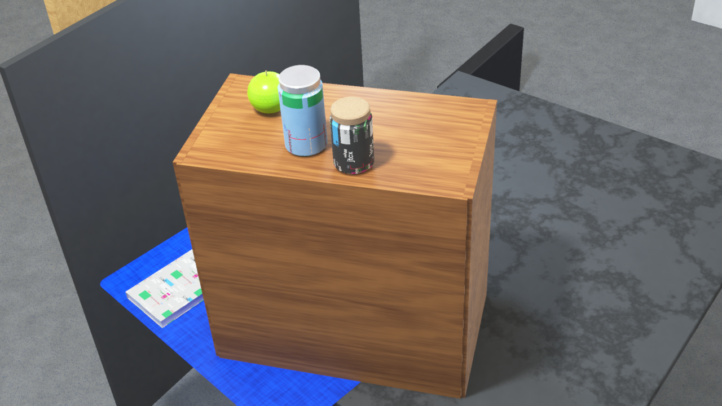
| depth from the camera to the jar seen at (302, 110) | 1.51 m |
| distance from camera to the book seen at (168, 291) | 2.02 m |
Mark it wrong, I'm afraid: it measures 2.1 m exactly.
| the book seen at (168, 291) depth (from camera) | 2.1 m |
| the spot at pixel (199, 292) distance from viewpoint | 2.09 m |
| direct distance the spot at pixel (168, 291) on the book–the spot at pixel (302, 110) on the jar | 0.72 m |
